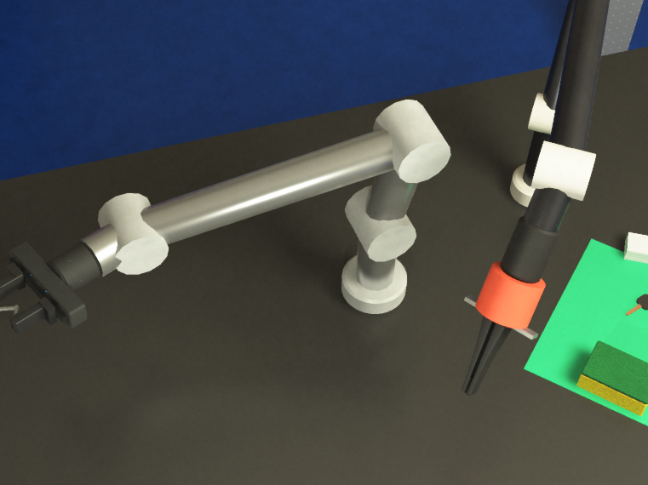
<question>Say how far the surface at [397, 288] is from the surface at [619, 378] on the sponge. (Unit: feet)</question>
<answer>approx. 1.1 feet</answer>
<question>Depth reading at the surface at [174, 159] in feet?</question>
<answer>approx. 6.2 feet</answer>
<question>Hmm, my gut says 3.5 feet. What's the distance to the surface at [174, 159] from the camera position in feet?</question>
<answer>approx. 6.2 feet</answer>
